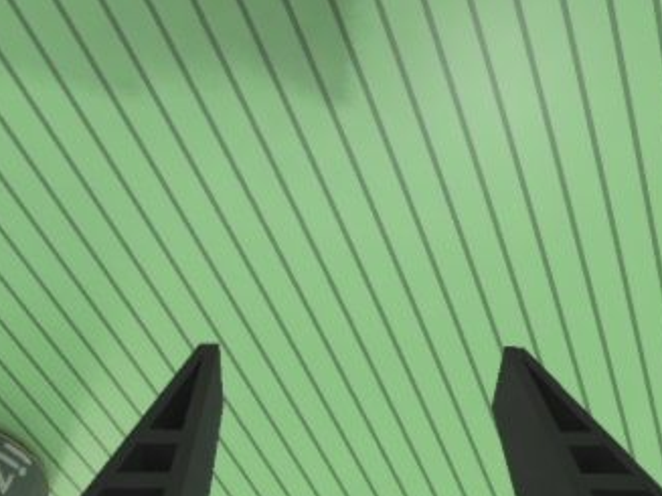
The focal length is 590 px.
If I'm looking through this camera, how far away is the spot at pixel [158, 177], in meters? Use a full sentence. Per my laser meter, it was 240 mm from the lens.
Measured from the camera, the spot at pixel [158, 177] is 0.24 m away.

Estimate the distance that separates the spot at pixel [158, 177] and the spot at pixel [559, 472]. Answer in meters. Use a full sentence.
The distance from the spot at pixel [158, 177] to the spot at pixel [559, 472] is 0.184 m.

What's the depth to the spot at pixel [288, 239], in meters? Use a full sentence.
The spot at pixel [288, 239] sits 0.257 m from the camera.

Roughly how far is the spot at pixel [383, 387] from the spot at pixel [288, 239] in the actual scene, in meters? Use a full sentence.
The Euclidean distance from the spot at pixel [383, 387] to the spot at pixel [288, 239] measures 0.097 m.

